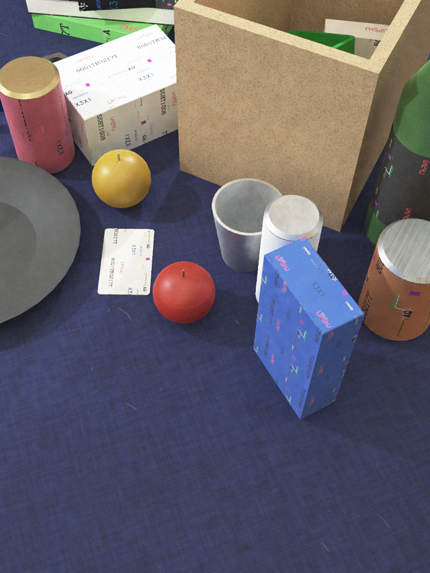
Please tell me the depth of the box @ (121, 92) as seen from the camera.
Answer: Roughly 32.8 inches from the viewpoint.
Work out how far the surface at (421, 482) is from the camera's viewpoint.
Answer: 26.1 inches or so.
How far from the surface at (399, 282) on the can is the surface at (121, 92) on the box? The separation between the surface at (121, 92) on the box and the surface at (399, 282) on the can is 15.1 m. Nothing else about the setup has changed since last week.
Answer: Roughly 15.1 inches. The 15.1 m figure must have the wrong number or unit.
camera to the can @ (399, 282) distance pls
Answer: Looks like 26.1 inches.
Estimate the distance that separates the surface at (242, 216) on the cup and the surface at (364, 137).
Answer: Around 6.2 inches, point to point.
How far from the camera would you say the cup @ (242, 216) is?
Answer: The cup @ (242, 216) sits about 31.2 inches away.
